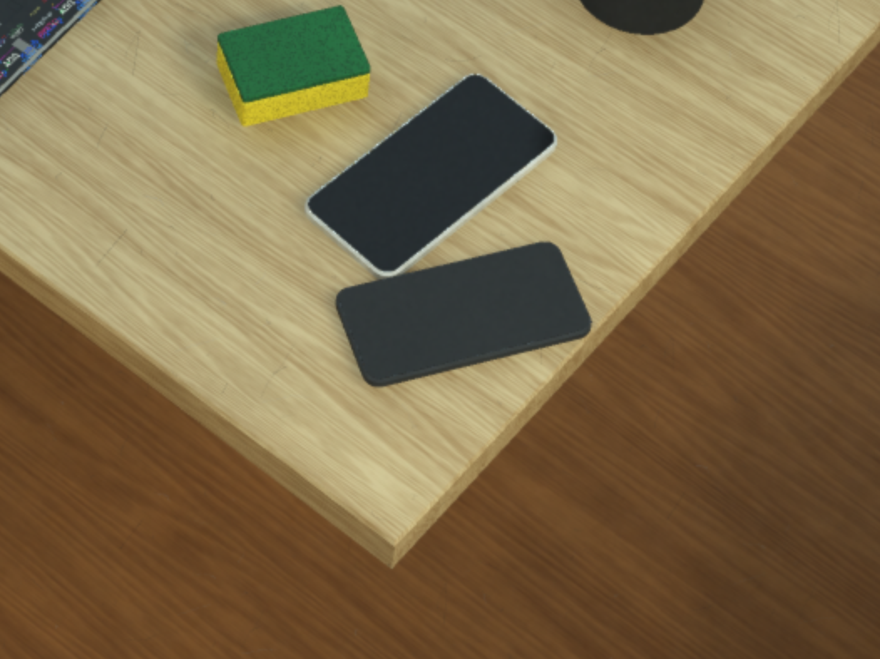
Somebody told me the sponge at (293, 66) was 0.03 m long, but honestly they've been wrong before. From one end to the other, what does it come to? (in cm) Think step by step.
Depth ≈ 179.8 cm
Edge pixels: (224, 81), (362, 48)
Span in the image = sqrt((362 - 224)^2 + (81 - 48)^2) = 142 px
Focal length ≈ 2830 px
True span = depth * span in the image / focal length = 179.8 * 142 / 2830 = 9.0 cm
